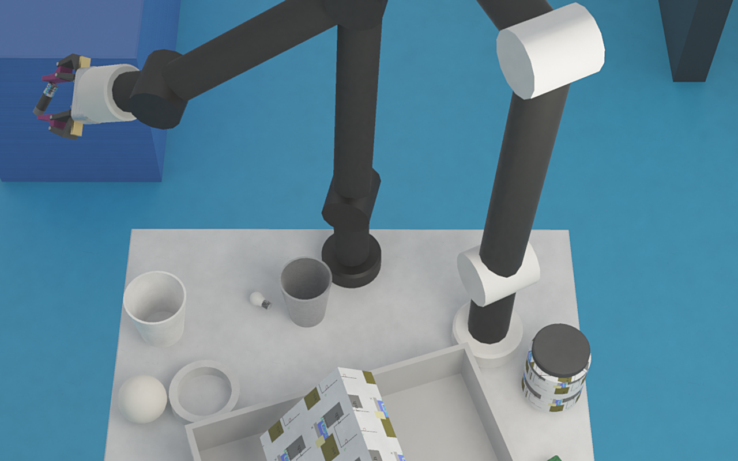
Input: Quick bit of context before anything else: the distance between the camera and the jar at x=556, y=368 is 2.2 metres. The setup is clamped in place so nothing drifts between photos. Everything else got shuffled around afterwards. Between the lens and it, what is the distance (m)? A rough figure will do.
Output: 2.2 metres
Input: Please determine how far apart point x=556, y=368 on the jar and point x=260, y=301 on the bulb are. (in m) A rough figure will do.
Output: 0.6 metres
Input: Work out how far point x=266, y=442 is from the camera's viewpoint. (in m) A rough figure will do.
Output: 2.2 metres
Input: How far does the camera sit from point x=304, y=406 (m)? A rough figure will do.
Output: 2.1 metres
